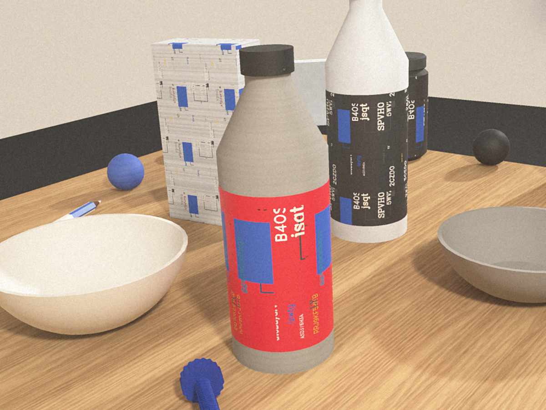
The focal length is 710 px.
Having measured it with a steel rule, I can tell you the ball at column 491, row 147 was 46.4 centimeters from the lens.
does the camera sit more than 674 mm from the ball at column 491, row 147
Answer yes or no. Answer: no
